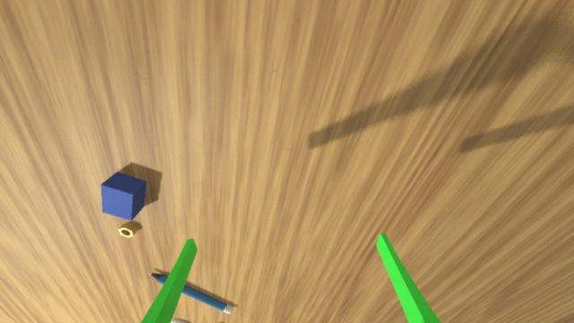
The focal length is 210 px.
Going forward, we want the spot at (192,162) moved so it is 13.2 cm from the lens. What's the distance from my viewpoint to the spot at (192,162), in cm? 16.9 centimetres
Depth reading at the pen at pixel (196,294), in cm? 26.4 centimetres
